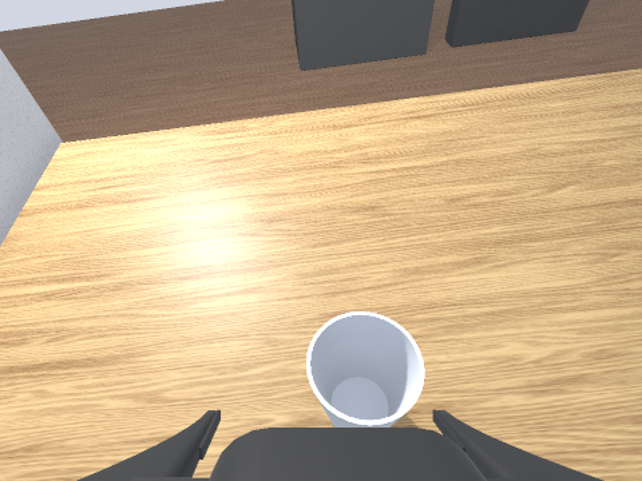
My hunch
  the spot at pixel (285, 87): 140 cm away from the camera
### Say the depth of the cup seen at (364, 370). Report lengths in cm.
33.9 cm

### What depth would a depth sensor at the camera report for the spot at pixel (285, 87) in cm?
253.5 cm

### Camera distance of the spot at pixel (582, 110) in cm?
61.4 cm

